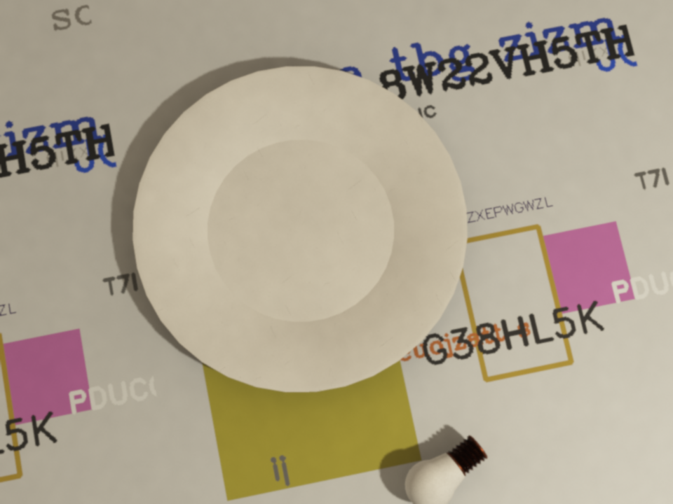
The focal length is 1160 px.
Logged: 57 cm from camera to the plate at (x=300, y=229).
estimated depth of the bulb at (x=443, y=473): 53 cm.
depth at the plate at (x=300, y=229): 57 cm.
